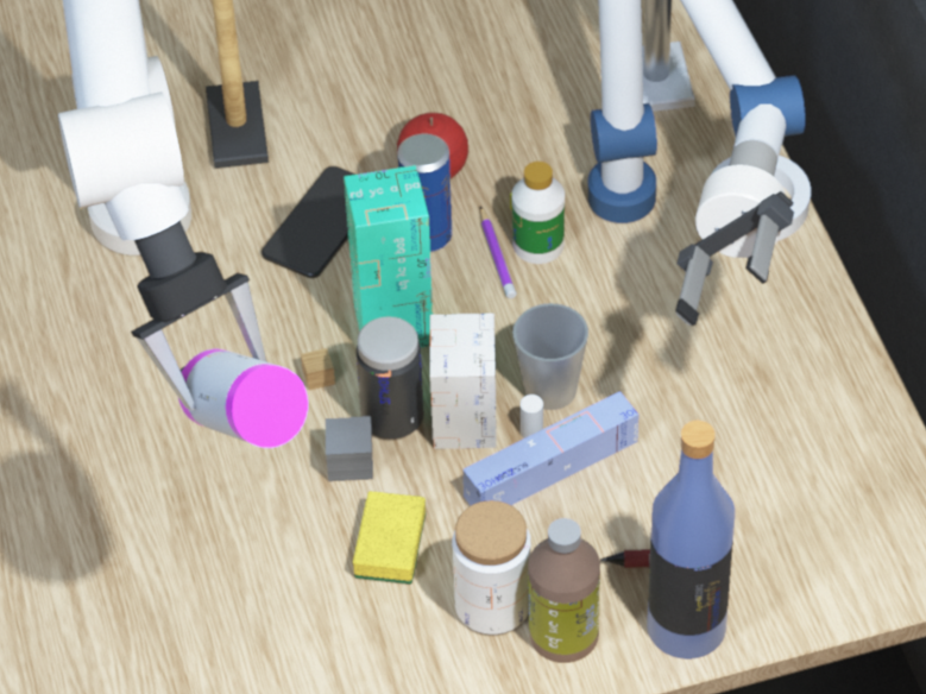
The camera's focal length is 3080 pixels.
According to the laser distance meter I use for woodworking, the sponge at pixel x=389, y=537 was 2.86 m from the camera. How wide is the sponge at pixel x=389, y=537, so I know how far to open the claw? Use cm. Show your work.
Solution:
Distance from the camera = 286.0 cm (as stated)
Endpoints: (359, 531), (419, 543)
Size in pixels = sqrt((419 - 359)**2 + (543 - 531)**2) = 61 px
Physical size = distance from the camera * size in pixels / focal length = 286.0 * 61 / 3080 = 5.7 cm
